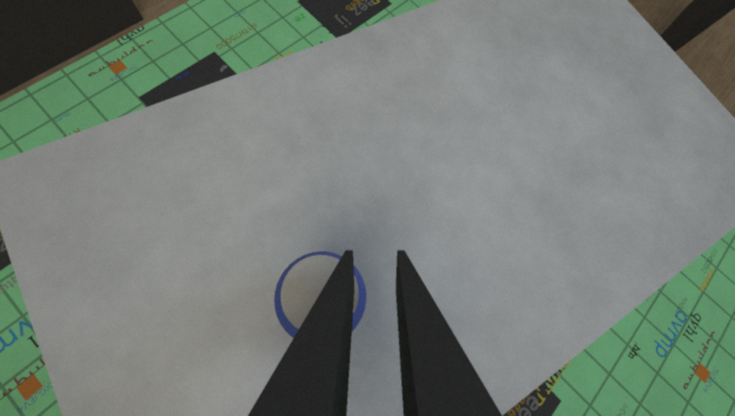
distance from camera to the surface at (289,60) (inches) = 11.8
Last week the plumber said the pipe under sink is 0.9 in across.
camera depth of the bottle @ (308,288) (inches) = 5
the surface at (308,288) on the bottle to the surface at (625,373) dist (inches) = 10.8
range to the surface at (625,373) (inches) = 10
